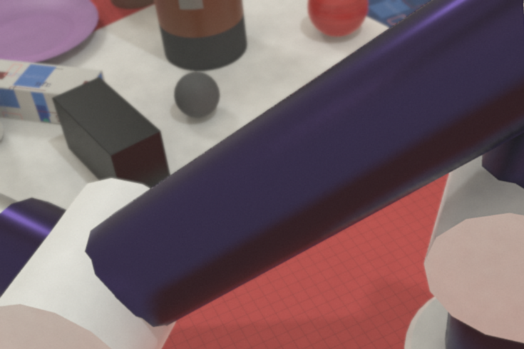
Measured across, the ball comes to 4 centimeters.
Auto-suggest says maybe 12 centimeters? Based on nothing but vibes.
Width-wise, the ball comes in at 4 centimeters.
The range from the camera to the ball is 72 centimeters.
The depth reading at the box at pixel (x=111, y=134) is 64 centimeters.
